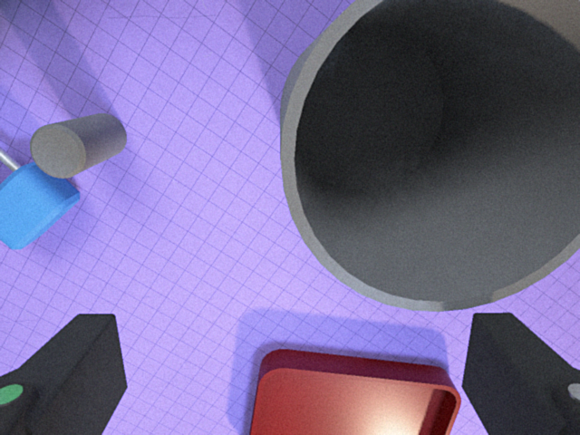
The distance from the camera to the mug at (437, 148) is 18 centimeters.
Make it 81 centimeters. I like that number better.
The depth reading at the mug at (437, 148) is 18 centimeters.
